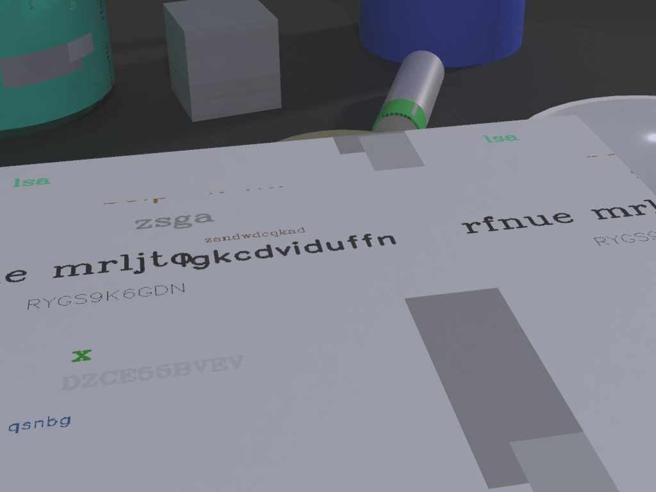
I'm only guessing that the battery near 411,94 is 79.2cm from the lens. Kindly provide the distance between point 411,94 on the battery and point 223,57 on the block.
about 7.5cm

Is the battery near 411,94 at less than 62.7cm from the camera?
yes

